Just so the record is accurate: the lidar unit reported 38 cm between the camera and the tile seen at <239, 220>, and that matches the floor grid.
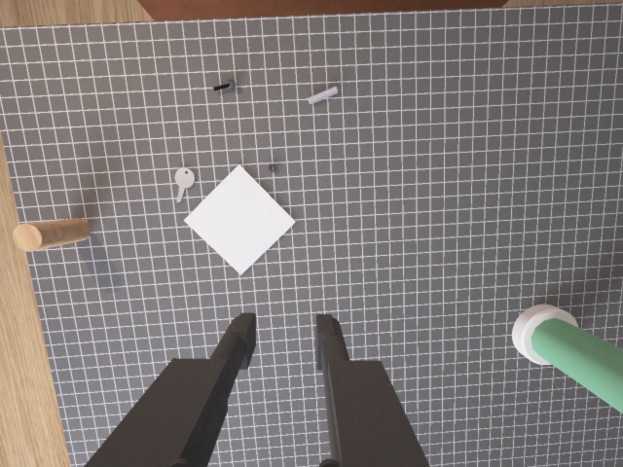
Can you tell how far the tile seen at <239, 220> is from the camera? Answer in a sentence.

In camera coordinates, the tile seen at <239, 220> has a depth of 38 cm.

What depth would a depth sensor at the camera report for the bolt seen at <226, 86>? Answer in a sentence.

The depth of the bolt seen at <226, 86> is 35.1 cm.

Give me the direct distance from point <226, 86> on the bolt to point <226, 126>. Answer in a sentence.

Measured point to point, point <226, 86> on the bolt and point <226, 126> are 4.9 cm apart.

